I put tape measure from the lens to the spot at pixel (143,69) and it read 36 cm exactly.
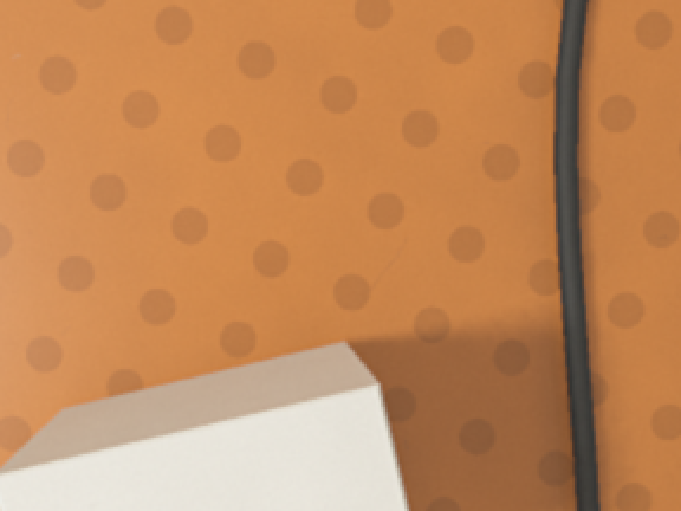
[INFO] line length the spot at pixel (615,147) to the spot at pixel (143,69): 17.5 cm
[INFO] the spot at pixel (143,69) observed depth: 36 cm
